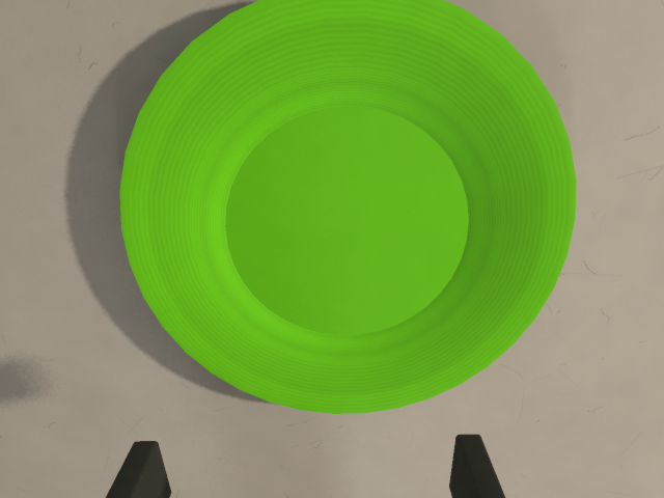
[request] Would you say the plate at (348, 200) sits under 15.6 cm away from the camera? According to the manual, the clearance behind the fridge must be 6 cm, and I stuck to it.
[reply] no
